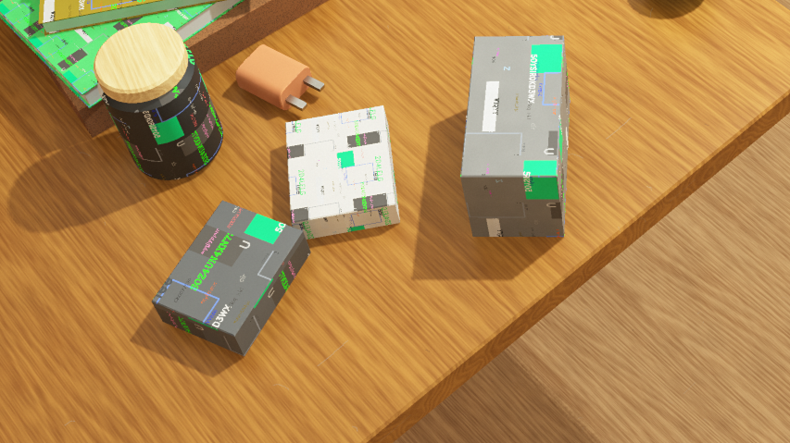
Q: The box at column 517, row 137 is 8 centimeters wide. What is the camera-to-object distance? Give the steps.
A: Actual span = 8.0 cm (your figure)
Edges: (465, 133), (567, 138)
Span in the image = √((567 - 465)² + (138 - 133)²) = 102 px
Focal length ≈ 1410 px
Depth = focal length × actual span / span in the image = 1410 × 8.0 / 102 = 110.6 cm
